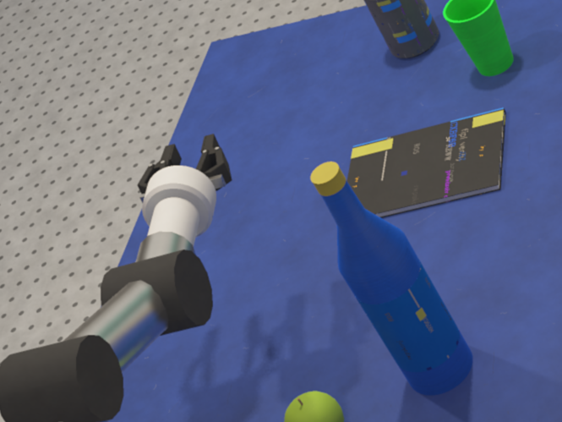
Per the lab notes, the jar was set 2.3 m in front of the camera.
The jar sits 2.3 m from the camera.
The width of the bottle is 0.09 m.
